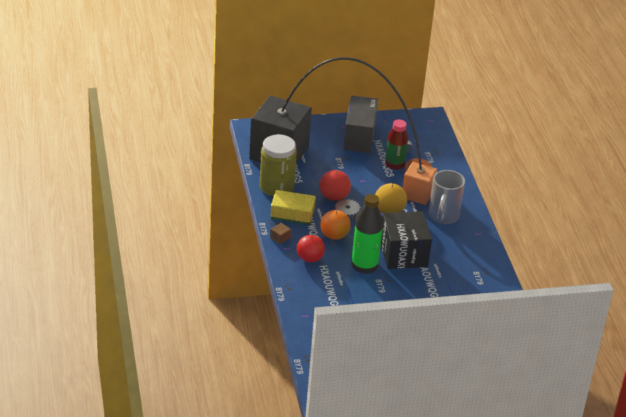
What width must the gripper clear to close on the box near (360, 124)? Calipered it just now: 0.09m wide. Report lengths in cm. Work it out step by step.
Physical span = 9.0 cm (as stated)
So the width is 9.0 cm.
